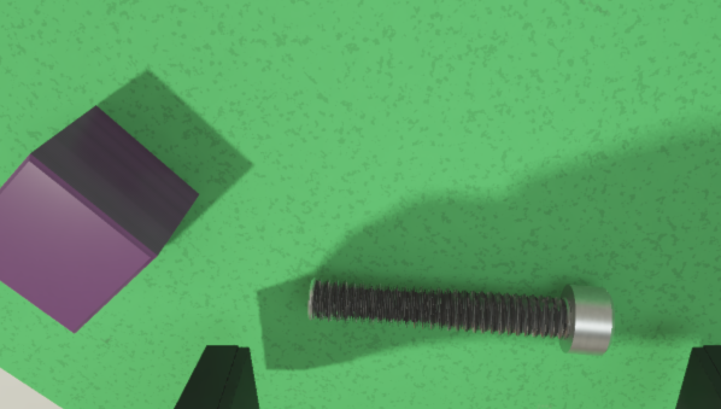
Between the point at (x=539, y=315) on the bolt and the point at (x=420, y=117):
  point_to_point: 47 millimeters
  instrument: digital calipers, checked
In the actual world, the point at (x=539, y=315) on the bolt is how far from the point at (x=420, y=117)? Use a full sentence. The Euclidean distance from the point at (x=539, y=315) on the bolt to the point at (x=420, y=117) measures 47 millimeters.
